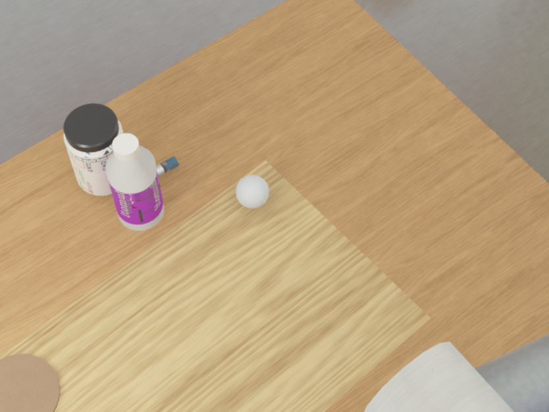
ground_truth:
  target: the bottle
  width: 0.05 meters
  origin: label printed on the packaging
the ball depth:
1.09 meters
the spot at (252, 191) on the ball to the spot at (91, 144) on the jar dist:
0.18 meters
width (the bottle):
0.05 meters
